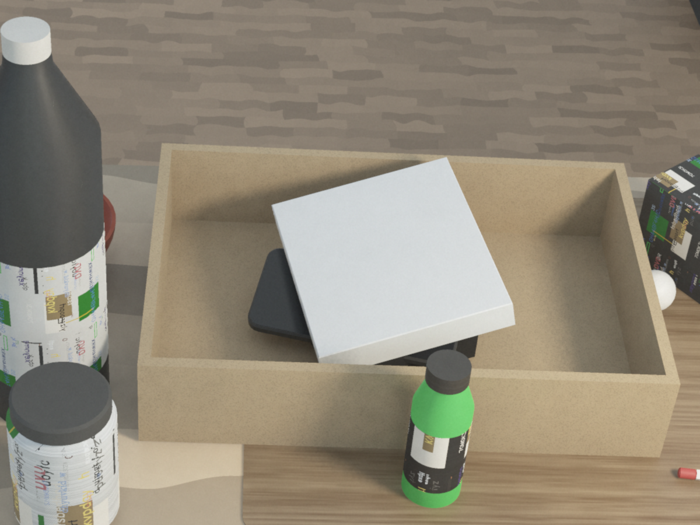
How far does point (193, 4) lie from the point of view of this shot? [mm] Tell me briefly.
I'd estimate 3075 mm.
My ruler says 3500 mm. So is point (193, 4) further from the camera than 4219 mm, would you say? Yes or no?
No.
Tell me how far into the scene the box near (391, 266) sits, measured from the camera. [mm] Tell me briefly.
It's 1375 mm away.
